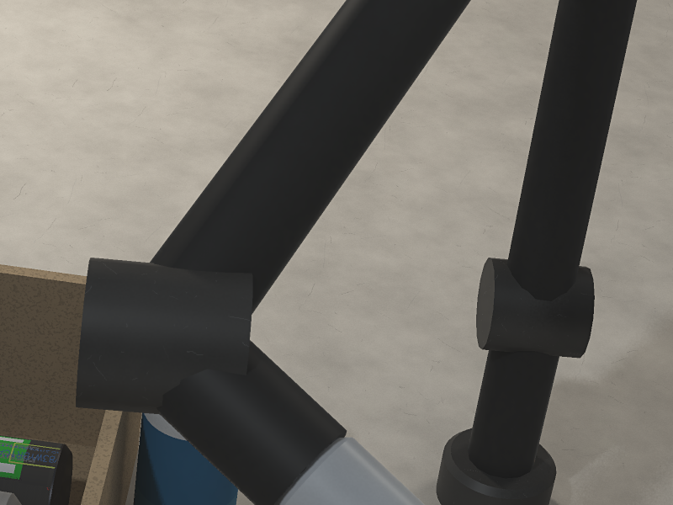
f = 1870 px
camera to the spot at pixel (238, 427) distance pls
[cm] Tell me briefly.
The camera is 63.8 cm from the spot at pixel (238, 427).

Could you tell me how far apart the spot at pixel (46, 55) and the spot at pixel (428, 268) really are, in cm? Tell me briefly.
I'd say 41.9 cm.

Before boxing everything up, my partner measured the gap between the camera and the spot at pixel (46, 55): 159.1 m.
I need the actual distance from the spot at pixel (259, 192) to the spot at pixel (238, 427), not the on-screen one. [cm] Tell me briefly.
9.1 cm

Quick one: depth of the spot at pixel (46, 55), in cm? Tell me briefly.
159.1 m can't be right. It looks like about 159.1 cm.

